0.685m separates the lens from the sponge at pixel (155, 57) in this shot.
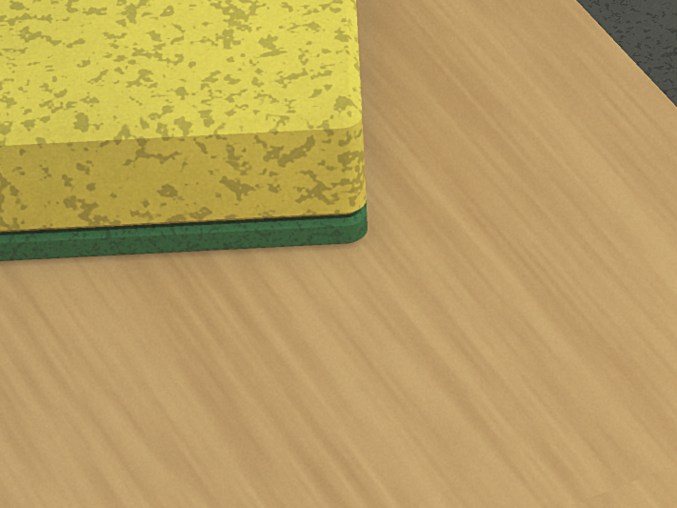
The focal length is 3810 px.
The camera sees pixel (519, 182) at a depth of 0.7m.
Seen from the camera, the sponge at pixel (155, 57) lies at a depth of 0.685m.
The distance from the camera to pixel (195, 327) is 0.673m.
